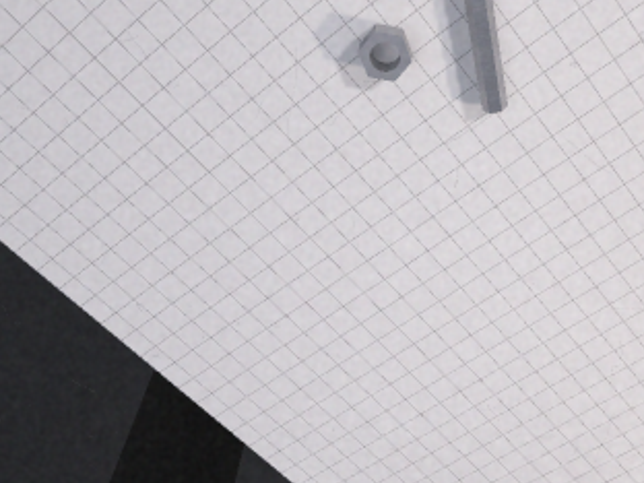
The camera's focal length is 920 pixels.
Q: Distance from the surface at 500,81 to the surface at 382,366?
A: 138 millimeters
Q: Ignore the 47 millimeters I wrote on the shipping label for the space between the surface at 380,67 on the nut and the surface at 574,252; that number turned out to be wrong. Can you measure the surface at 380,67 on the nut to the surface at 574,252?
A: 108 millimeters
